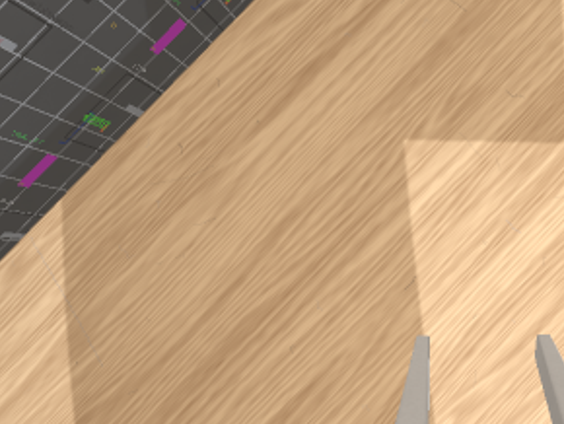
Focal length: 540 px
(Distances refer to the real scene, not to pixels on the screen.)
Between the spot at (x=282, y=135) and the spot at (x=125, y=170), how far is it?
3.2 inches.
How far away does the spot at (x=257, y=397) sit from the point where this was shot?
10.3 inches.
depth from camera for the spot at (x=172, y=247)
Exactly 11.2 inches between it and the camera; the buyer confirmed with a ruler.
11.2 inches.
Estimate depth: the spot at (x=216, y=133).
11.2 inches.
